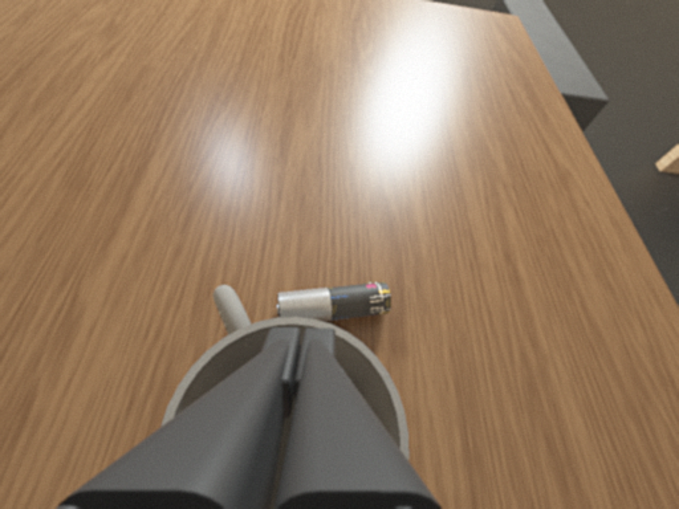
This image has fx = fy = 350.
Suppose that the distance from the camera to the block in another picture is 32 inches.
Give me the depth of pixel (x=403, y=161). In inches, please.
12.6 inches
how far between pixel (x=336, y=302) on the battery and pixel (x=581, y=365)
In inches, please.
6.8 inches
